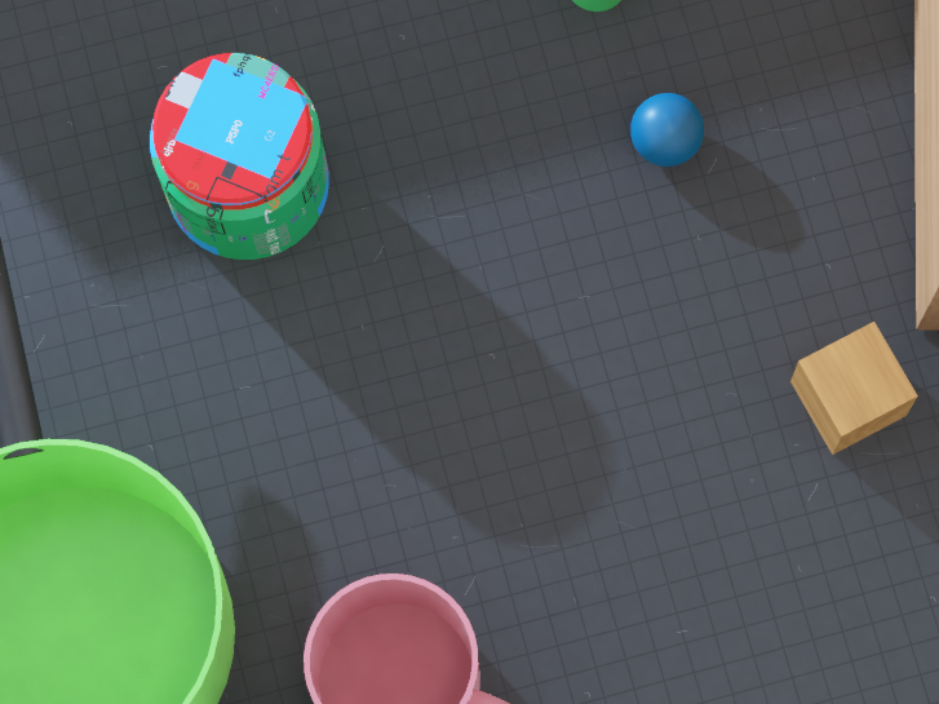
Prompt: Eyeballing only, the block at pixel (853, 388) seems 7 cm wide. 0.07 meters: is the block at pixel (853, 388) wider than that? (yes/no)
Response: No

